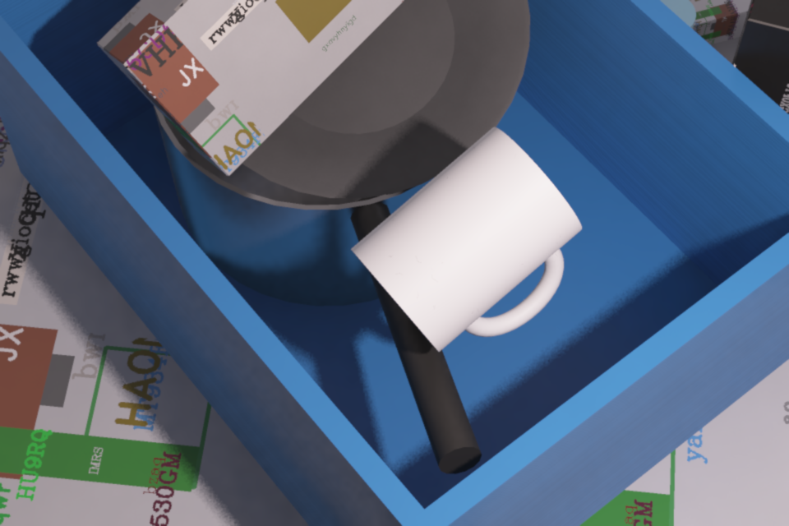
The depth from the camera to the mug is 75.7cm.
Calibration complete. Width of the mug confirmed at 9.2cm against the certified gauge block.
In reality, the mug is 9.2cm wide.
